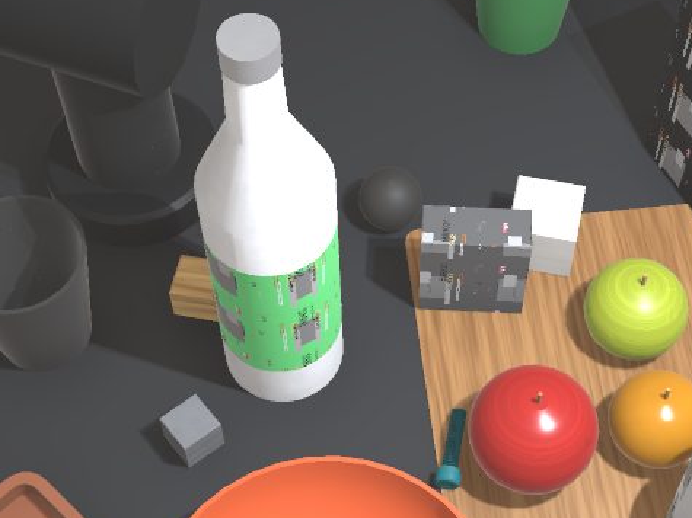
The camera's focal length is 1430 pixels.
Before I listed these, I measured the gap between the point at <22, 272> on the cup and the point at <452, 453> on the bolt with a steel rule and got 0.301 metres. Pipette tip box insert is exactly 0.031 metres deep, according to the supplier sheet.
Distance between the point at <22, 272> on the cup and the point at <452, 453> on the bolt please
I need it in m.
0.301 metres
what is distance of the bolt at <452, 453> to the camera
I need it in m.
0.871 metres
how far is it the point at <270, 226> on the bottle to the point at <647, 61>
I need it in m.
0.423 metres
